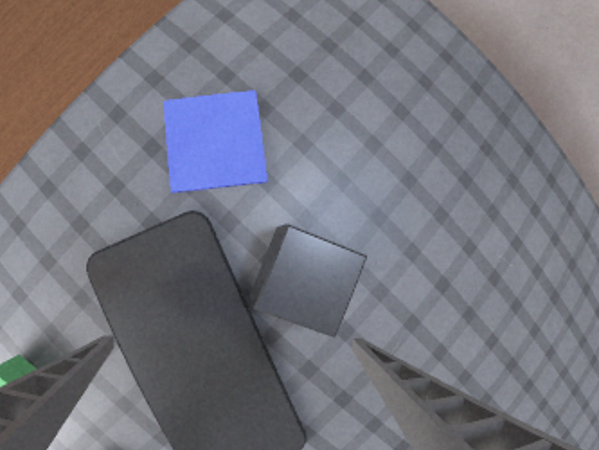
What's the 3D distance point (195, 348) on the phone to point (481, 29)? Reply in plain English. Approximately 0.541 m.
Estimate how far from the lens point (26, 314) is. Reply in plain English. Somewhere near 0.184 m.
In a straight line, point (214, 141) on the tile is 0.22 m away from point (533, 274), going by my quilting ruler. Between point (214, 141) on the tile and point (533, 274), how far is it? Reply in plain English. 0.22 m
